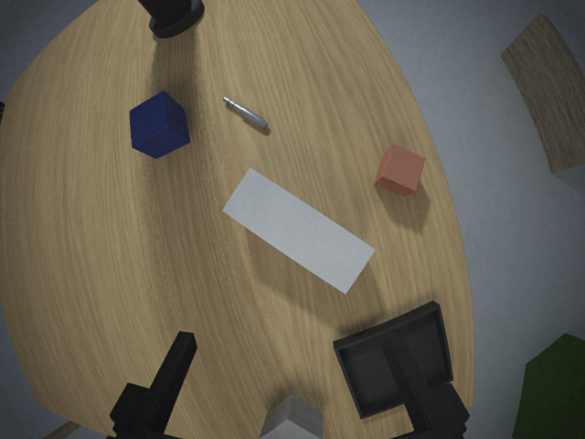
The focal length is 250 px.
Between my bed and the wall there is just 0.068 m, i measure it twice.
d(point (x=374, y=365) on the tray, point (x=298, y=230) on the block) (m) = 0.167
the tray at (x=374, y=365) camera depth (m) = 0.22
